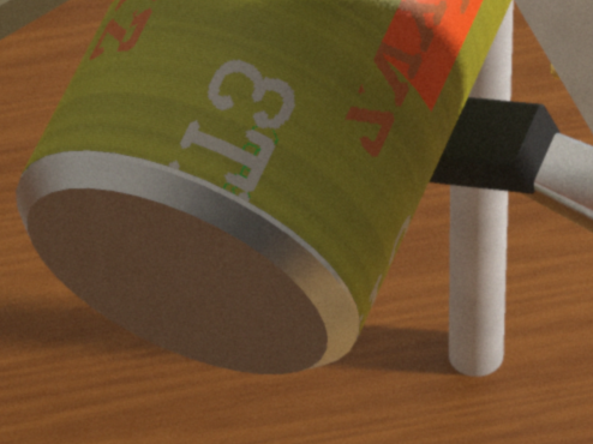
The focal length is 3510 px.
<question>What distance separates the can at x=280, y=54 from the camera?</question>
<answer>60.7 cm</answer>
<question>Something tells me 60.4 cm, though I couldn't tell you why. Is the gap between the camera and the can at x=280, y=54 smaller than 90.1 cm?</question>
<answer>Yes</answer>
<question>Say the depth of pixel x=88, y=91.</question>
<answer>61.5 cm</answer>
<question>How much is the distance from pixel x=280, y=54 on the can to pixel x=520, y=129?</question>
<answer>6.7 cm</answer>
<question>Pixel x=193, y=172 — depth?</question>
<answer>59.6 cm</answer>
